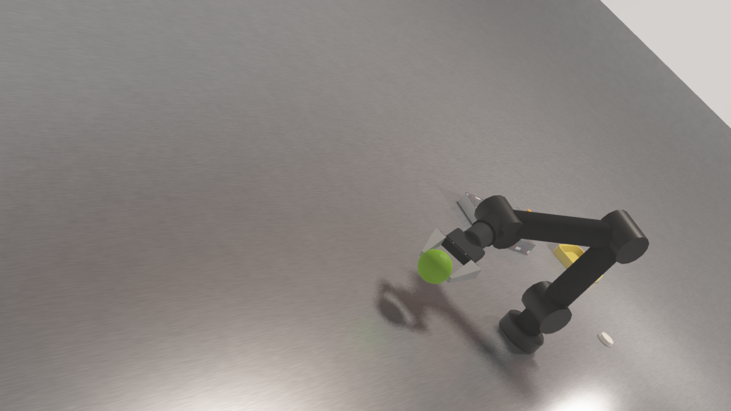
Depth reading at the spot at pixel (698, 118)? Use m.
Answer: Approximately 6.78m
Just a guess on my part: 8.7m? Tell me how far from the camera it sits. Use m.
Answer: Approximately 6.78m
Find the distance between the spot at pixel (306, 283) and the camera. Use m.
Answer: Approximately 2.26m
